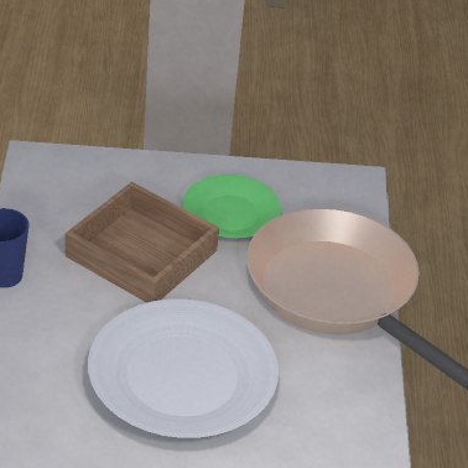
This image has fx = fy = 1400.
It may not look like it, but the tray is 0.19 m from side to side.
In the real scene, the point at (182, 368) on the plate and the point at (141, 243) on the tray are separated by 0.28 m, point to point.
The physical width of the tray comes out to 0.19 m.
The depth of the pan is 2.23 m.
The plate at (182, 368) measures 0.28 m across.
